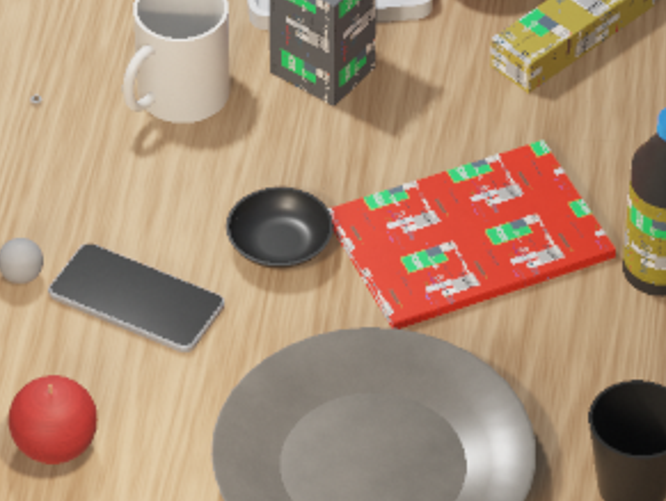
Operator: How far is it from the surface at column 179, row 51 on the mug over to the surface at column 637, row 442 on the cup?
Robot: 1.8 ft
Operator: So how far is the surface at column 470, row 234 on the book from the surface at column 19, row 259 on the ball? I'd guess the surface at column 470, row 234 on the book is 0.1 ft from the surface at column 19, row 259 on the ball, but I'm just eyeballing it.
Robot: 1.3 ft
